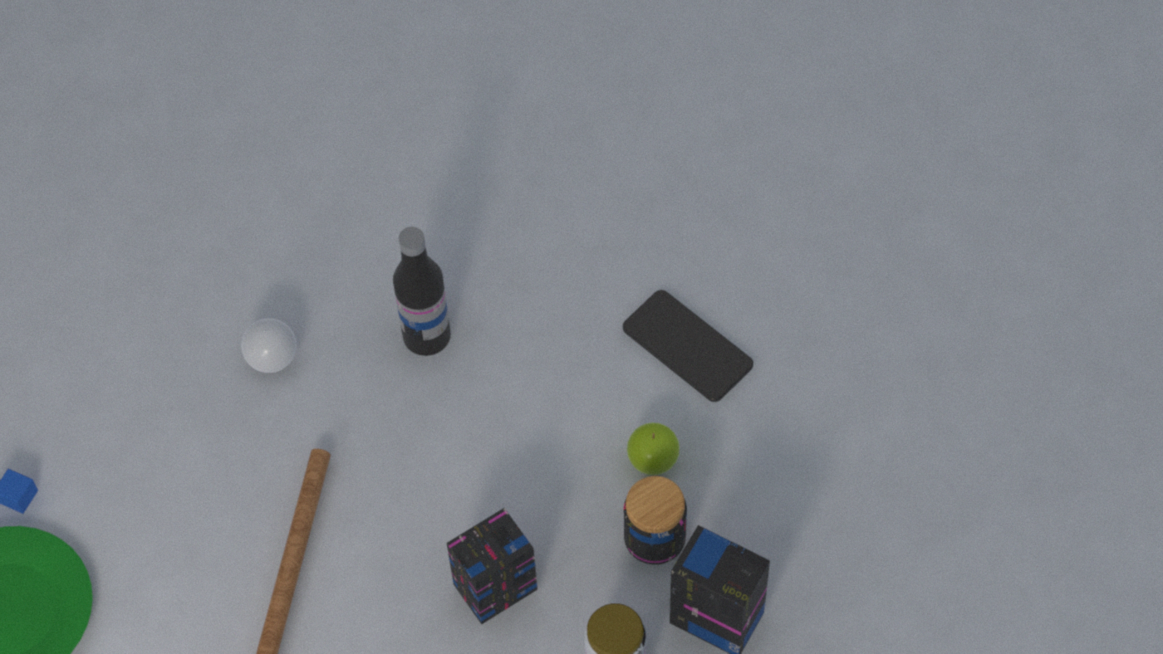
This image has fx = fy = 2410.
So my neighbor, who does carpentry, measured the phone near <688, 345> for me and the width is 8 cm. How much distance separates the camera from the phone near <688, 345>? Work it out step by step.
Real size ≈ 8.0 cm (your figure)
Opposite edges: (669, 368), (705, 323)
Size in pixels = √((705 - 669)² + (368 - 323)²) = 58 px
Distance = focal length × real size / size in pixels = 2410 × 8.0 / 58 = 332.4 cm
